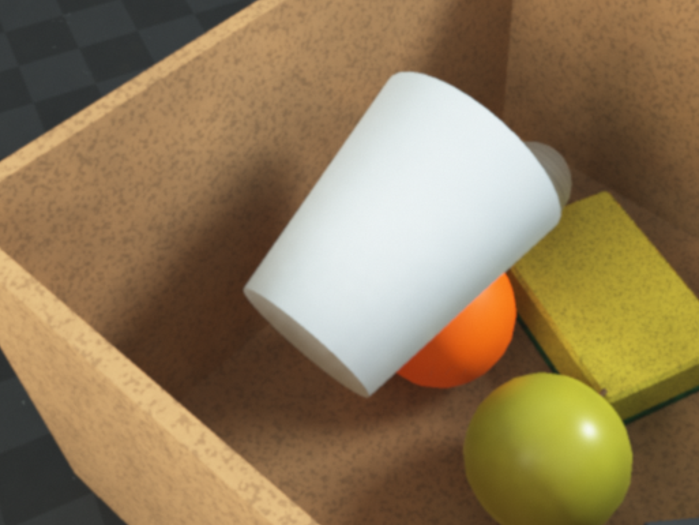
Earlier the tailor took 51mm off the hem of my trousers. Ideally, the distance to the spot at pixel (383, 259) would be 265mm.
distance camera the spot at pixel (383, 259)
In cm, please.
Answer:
~33.9 centimetres
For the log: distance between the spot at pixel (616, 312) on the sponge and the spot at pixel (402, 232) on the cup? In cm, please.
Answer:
~14.4 centimetres
